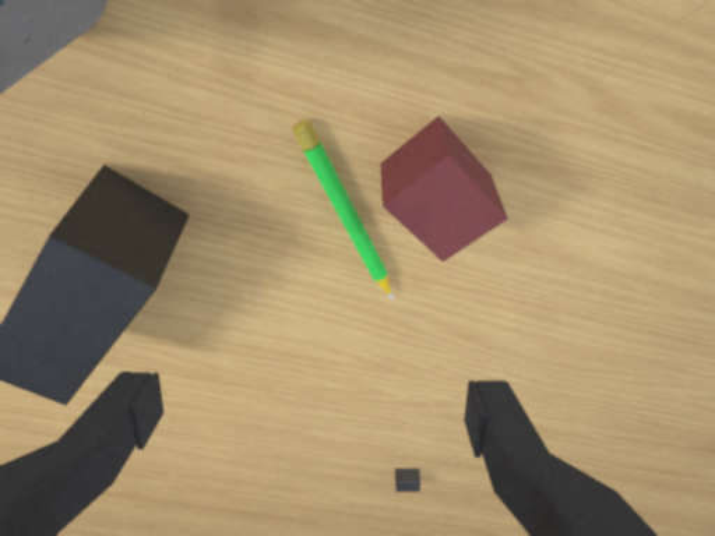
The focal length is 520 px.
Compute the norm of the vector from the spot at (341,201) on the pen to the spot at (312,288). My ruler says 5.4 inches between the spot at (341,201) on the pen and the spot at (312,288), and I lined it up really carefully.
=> 5.4 inches
